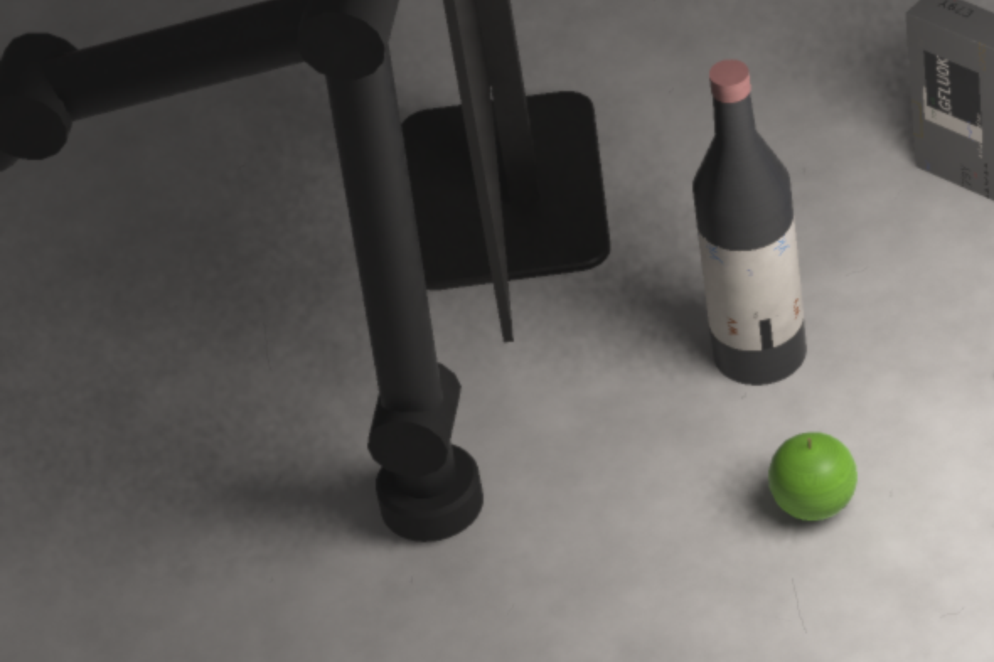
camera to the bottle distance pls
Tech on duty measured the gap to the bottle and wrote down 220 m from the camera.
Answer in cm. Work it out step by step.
220 m can't be right, so I'll go by the picture.
Physical span ≈ 7.3 cm
Endpoints: (698, 227), (792, 217)
Apparent span = √((792 − 698)² + (227 − 217)²) = 95 px
Focal length ≈ 3850 px
Distance = focal length × physical span / apparent span = 3850 × 7.3 / 95 = 295.8 cm
